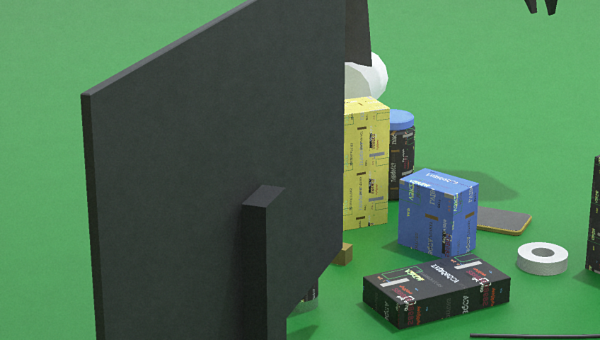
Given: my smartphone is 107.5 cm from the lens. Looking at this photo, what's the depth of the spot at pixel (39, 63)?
approximately 270.5 cm
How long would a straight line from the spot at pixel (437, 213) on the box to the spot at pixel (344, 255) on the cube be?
approximately 14.3 cm
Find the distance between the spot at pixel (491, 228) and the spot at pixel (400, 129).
approximately 21 cm
